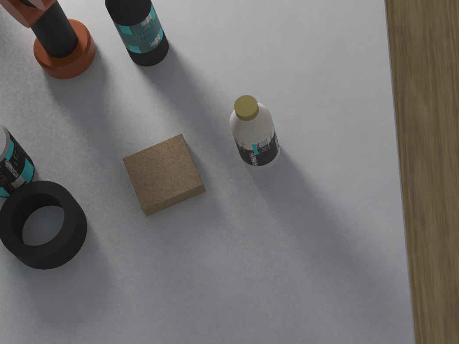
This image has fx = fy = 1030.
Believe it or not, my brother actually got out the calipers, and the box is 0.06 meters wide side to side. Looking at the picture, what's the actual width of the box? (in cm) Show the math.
Actual size = 6.0 cm (as stated)
So the width is 6.0 cm.
